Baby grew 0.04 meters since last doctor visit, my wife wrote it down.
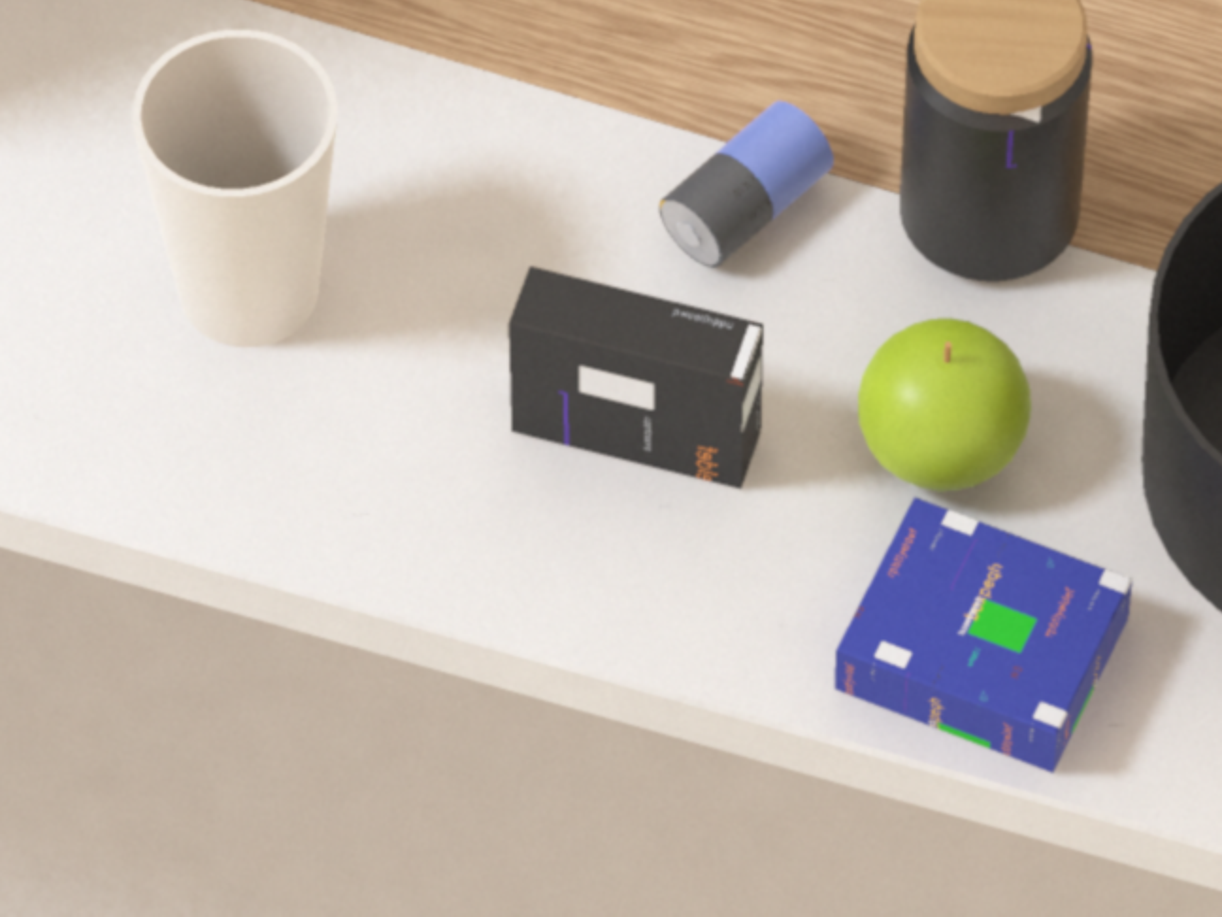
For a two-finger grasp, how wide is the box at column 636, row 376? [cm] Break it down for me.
Depth ≈ 269.0 cm
Endpoints: (509, 345), (760, 408)
Size in the image = sqrt((760 - 509)^2 + (408 - 345)^2) = 259 px
Focal length ≈ 7450 px
Physical size = depth * size in the image / focal length = 269.0 * 259 / 7450 = 9.4 cm
